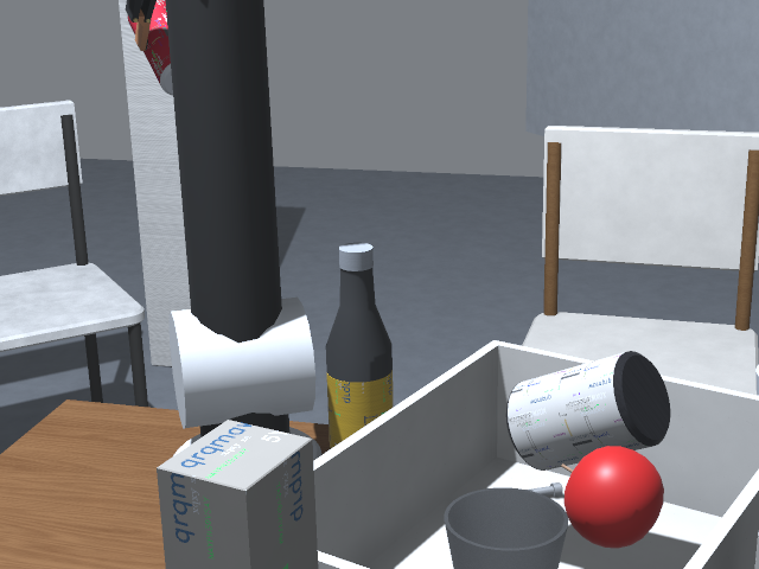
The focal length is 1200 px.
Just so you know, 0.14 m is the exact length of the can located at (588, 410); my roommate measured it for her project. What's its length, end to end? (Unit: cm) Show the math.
True size ≈ 14.0 cm (from the question)
So the length is 14.0 cm.
